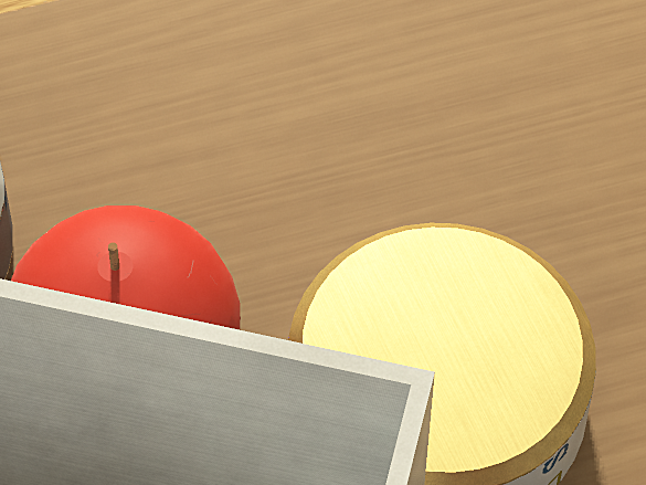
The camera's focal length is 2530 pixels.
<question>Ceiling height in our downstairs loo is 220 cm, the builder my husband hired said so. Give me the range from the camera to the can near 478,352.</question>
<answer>It's 69.2 cm away.</answer>
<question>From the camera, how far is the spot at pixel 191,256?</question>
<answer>I'd estimate 68.4 cm.</answer>
